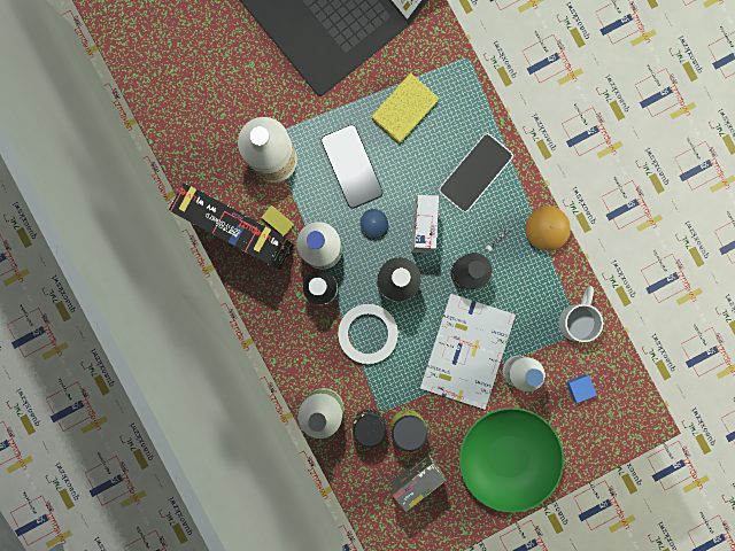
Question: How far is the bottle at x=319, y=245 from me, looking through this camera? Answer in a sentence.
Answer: The camera depth at the bottle at x=319, y=245 is 201 centimetres.

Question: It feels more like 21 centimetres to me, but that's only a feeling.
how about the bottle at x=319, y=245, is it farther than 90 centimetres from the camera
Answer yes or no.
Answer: yes

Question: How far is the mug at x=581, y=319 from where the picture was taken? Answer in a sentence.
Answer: Relative to the camera, the mug at x=581, y=319 sits at a depth of 231 centimetres.

